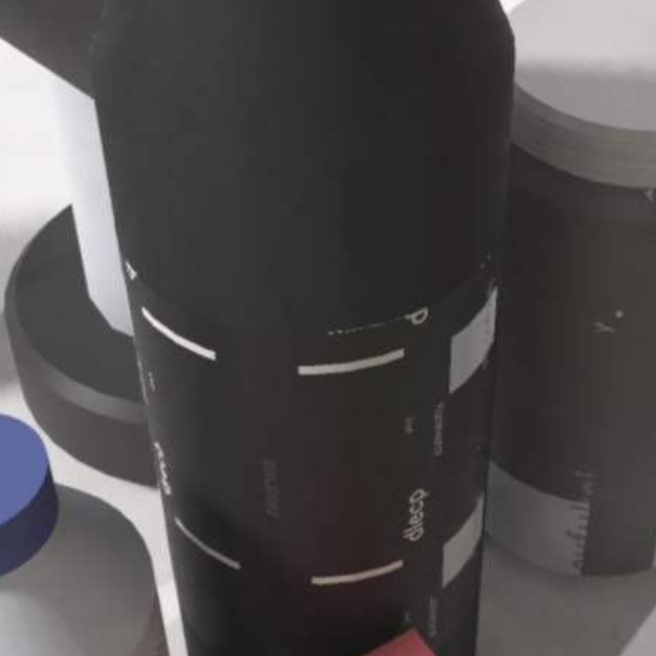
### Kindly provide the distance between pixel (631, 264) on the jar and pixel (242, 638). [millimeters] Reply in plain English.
Approximately 120 millimetres.

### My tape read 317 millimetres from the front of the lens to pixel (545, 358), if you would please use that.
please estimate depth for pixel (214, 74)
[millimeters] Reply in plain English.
That's 205 millimetres.

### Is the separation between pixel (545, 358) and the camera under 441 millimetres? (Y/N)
Y

